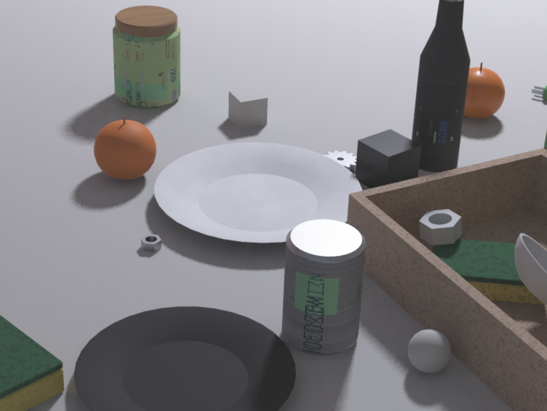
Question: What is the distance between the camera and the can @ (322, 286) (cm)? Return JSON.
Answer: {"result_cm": 107.6}

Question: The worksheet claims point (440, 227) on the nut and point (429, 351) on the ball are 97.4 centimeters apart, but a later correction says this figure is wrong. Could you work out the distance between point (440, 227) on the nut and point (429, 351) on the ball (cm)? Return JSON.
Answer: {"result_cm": 19.4}

